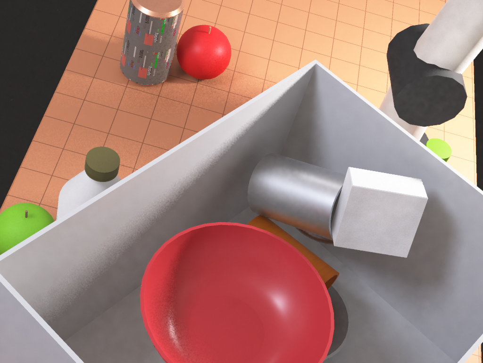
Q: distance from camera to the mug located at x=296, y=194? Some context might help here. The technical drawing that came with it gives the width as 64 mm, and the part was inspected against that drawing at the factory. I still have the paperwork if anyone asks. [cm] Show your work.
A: Actual span = 6.4 cm (given)
Endpoints: (288, 224), (306, 163)
Span in pixels = sqrt((306 - 288)**2 + (224 - 163)**2) = 64 px
Focal length ~ 850 px
Depth = focal length * actual span / span in pixels = 850 * 6.4 / 64 = 85.0 cm
